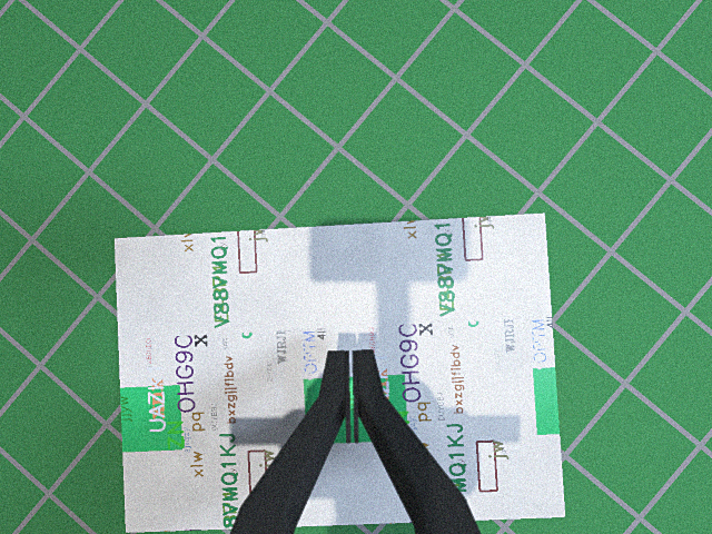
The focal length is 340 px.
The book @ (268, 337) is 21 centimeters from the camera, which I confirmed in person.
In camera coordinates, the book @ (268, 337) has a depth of 21 centimeters.
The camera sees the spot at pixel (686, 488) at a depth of 22 centimeters.
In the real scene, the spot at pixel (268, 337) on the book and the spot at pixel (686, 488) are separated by 29 centimeters, point to point.
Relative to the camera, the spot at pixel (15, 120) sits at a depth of 24 centimeters.
